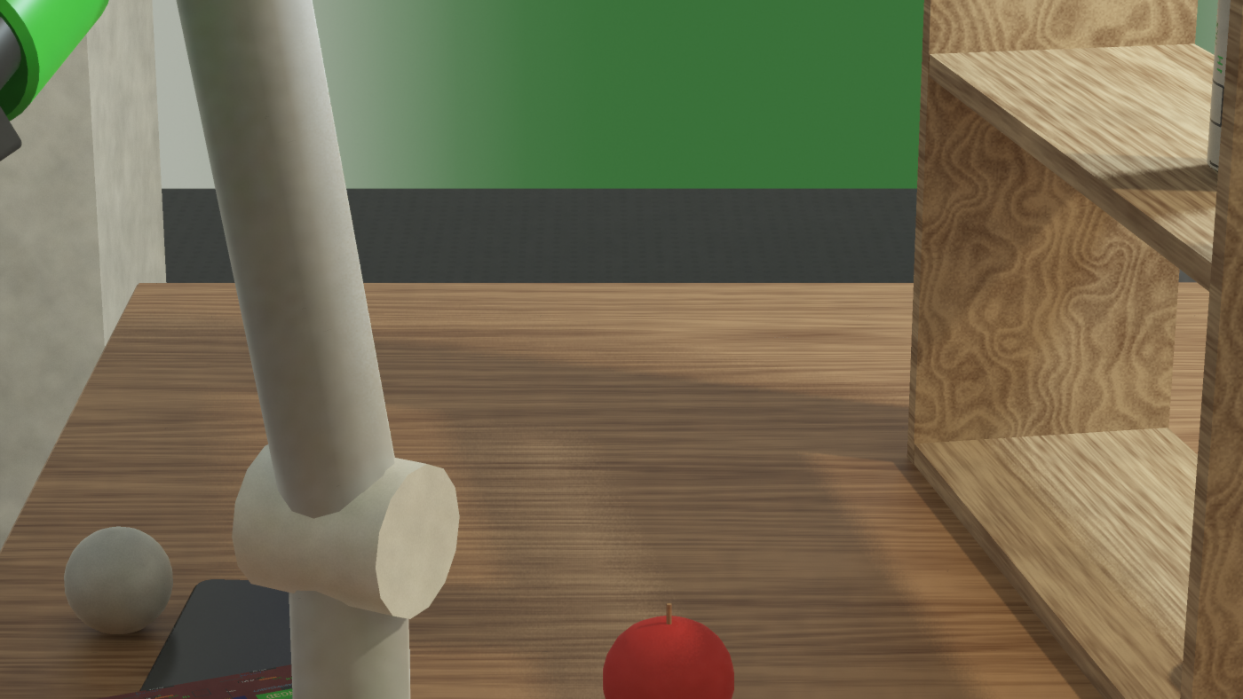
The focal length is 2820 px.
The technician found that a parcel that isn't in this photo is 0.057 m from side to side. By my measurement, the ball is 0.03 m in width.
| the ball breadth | 0.03 m |
